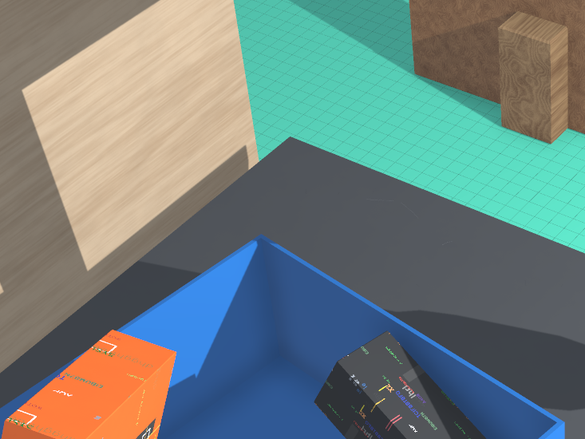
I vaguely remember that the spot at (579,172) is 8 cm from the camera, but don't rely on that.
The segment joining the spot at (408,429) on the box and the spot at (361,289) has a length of 38 cm.
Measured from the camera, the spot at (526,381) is 165 cm away.
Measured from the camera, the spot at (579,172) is 292 cm away.
